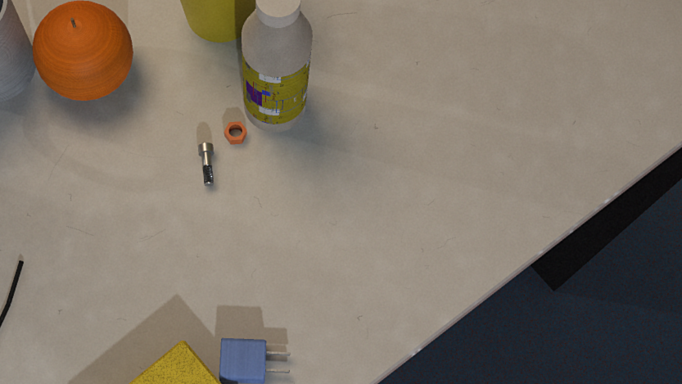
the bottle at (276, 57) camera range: 63.6 centimetres
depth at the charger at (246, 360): 65.2 centimetres
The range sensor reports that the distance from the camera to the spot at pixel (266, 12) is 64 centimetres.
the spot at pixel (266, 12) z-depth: 64 centimetres
